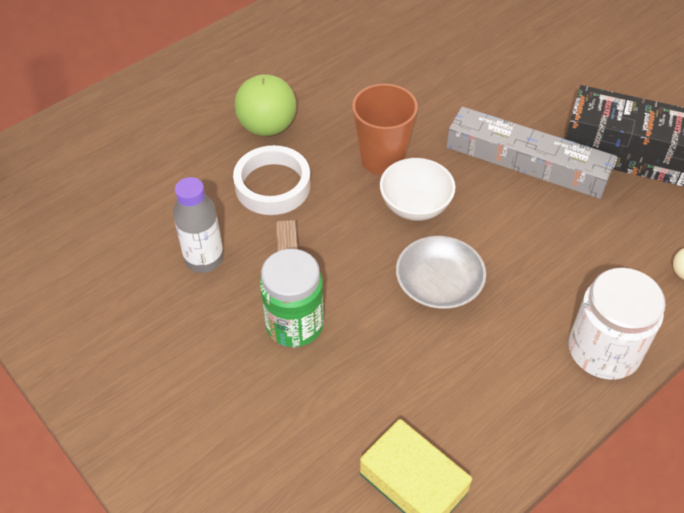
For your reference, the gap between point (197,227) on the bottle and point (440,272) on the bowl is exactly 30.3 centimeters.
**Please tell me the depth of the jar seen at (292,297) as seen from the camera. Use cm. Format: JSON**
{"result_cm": 94.9}

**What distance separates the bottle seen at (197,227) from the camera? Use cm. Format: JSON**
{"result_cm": 102.7}

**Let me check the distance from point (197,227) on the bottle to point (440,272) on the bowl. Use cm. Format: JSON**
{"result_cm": 30.3}

